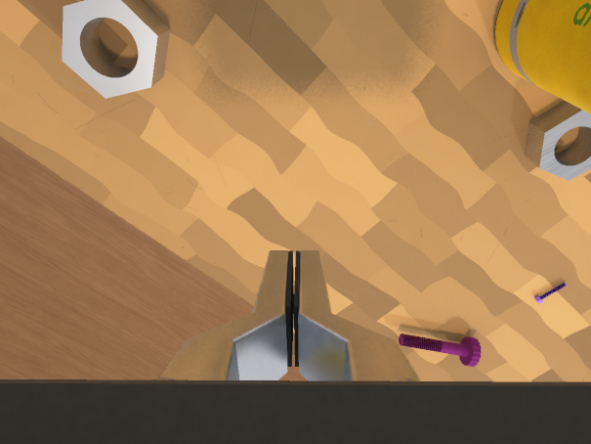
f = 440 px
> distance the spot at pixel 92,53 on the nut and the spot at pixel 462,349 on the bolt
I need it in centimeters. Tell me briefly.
Close to 27.5 cm.
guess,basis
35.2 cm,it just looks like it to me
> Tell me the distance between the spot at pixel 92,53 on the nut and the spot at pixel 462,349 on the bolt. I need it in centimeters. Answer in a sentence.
That's roughly 27.5 cm.
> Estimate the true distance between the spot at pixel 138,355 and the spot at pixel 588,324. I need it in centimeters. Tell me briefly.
Around 145.3 cm, point to point.
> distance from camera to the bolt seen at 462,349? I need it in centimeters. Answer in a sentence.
It's about 28.9 cm away.
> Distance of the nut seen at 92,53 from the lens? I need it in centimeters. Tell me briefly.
Roughly 19.7 cm from the viewpoint.
